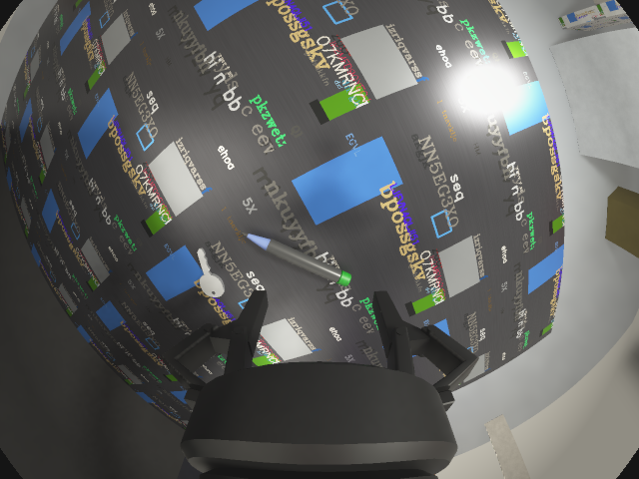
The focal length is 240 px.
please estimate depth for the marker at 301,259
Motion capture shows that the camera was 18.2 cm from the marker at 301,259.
18.2 cm

